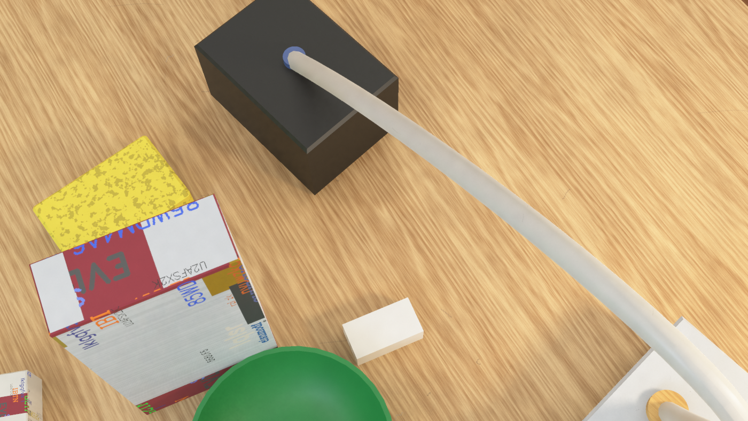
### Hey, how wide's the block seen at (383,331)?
3cm

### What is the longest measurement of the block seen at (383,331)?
5cm

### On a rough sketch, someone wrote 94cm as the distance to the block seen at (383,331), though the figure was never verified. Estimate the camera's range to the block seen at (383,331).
58cm

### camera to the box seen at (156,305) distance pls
43cm

